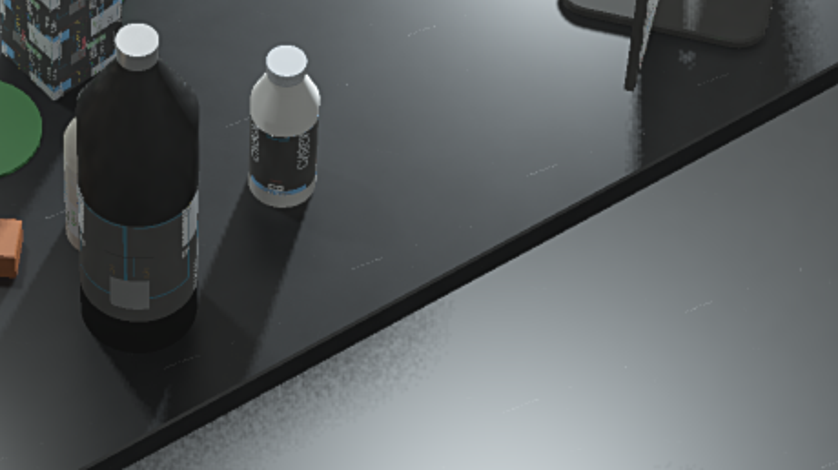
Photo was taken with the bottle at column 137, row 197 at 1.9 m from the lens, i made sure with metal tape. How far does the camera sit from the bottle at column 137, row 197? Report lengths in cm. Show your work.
Distance = 190.0 cm (your figure)
No estimate is needed, so the answer is 190.0 cm.
